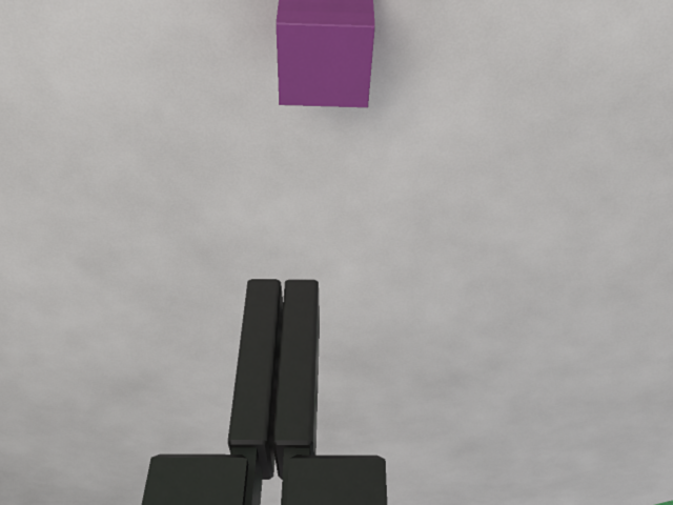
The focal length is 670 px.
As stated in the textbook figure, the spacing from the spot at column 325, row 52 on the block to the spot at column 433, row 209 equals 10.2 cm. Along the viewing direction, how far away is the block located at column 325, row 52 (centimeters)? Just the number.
18.7
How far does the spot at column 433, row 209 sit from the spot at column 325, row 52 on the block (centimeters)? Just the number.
10.2
